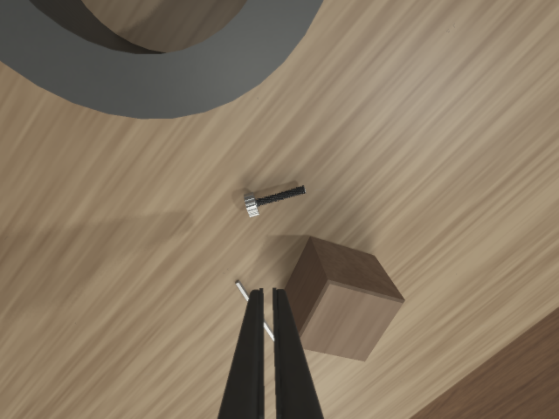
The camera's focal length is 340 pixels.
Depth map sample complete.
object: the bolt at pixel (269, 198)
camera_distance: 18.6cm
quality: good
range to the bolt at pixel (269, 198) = 18.6cm.
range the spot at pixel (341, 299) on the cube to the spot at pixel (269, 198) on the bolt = 6.5cm.
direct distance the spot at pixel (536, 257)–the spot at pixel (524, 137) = 9.4cm.
